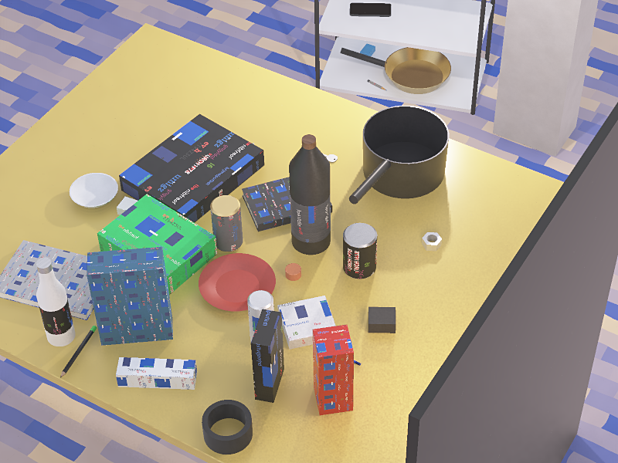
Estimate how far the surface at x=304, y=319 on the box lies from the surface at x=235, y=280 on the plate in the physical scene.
~21cm
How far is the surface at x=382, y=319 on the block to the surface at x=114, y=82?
Approximately 105cm.
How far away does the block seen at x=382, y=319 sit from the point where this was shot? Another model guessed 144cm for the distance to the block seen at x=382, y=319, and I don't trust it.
It's roughly 278cm from the lens.
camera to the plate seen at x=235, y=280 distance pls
290cm or so.
